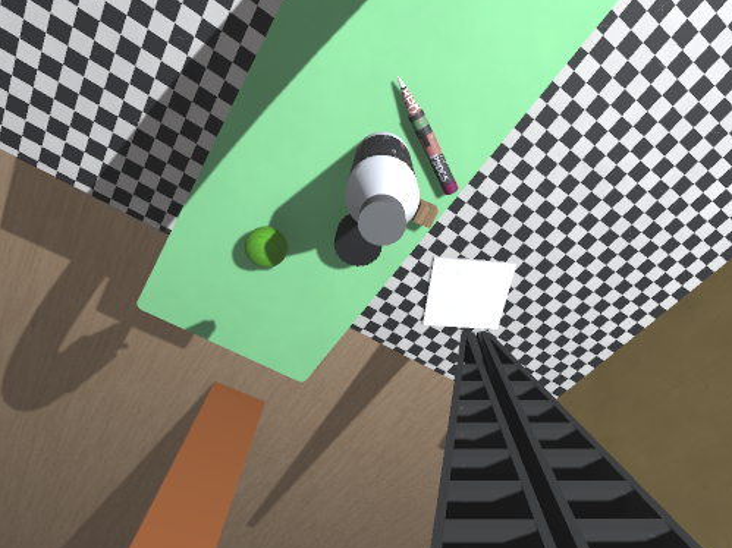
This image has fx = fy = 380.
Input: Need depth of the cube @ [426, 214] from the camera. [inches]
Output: 14.9
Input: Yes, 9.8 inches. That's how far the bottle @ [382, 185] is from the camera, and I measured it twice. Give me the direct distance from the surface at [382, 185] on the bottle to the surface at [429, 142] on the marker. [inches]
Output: 5
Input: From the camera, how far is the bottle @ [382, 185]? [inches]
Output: 9.8
